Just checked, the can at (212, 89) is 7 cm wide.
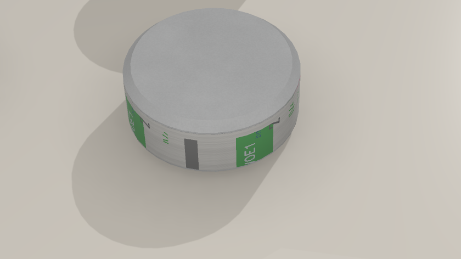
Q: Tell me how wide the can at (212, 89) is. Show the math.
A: True size ≈ 7.0 cm (your figure)
There's nothing to calculate: the width is 7.0 cm.
